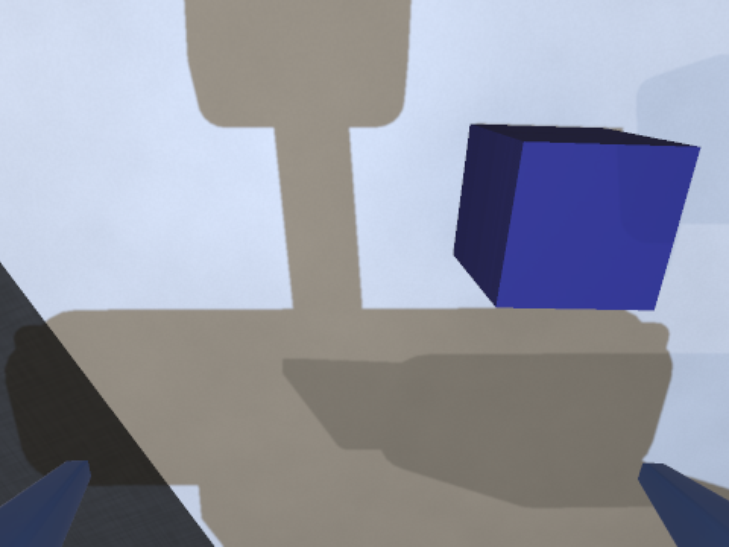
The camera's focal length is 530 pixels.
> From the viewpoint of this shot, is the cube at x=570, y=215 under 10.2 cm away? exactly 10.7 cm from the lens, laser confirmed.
no
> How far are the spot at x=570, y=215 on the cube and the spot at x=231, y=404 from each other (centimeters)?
10.3
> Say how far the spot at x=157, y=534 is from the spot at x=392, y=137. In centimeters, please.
14.3
